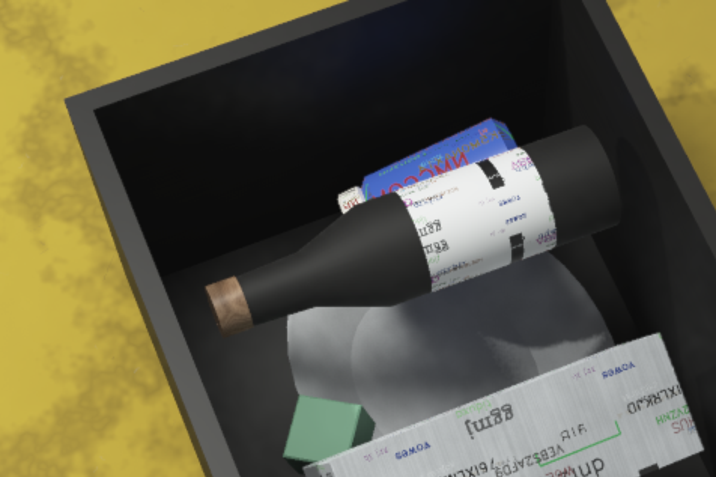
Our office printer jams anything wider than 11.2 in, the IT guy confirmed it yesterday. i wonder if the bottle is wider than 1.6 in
yes
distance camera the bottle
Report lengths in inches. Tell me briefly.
Relative to the camera, the bottle sits at a depth of 44.2 in.
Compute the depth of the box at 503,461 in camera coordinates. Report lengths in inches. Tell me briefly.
The depth of the box at 503,461 is 42.7 in.
